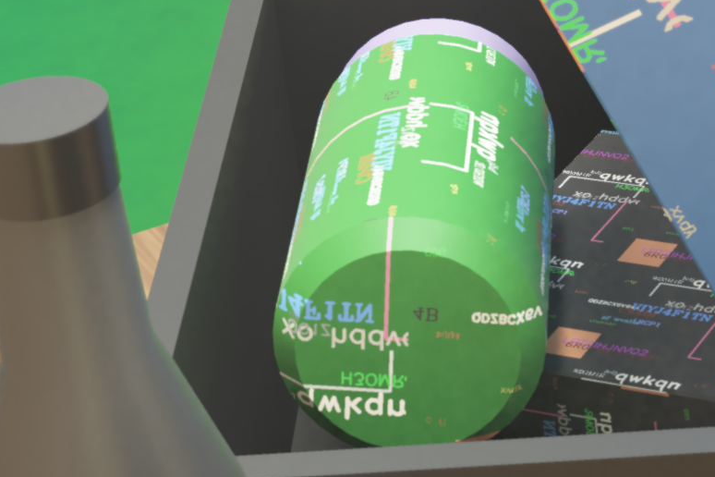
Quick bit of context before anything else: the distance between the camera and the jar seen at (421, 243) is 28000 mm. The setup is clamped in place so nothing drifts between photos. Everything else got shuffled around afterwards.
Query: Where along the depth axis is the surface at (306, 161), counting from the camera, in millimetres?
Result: 947 mm
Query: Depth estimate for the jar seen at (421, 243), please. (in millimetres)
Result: I think there's been a mix-up: it looks like 715 mm, not 28000 mm.
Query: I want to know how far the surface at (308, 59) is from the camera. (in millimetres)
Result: 930 mm
